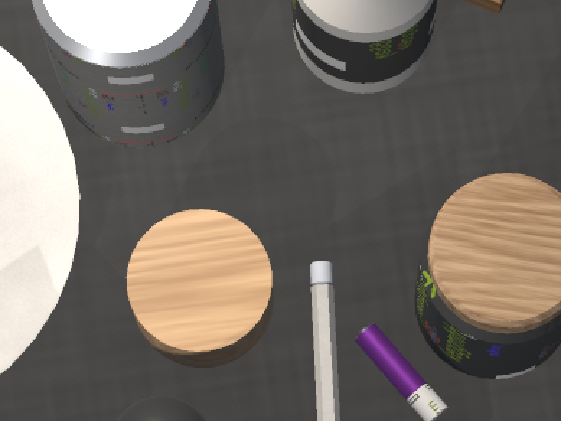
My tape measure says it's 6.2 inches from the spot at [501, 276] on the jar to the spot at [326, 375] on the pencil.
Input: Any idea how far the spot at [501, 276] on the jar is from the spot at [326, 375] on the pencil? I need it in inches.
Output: 6.2 inches
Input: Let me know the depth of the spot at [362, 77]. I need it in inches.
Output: 60.8 inches
